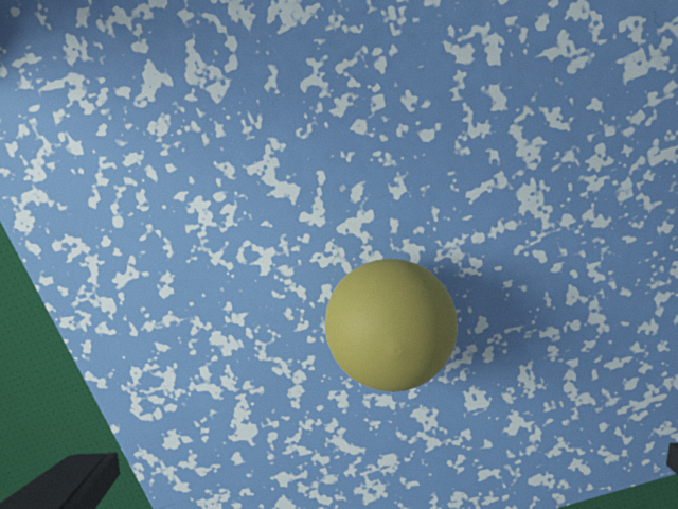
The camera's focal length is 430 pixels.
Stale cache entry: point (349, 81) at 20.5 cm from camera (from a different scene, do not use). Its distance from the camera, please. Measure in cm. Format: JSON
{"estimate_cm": 20.4}
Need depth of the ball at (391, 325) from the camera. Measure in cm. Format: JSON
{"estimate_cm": 16.8}
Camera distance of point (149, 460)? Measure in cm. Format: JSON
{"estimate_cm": 24.9}
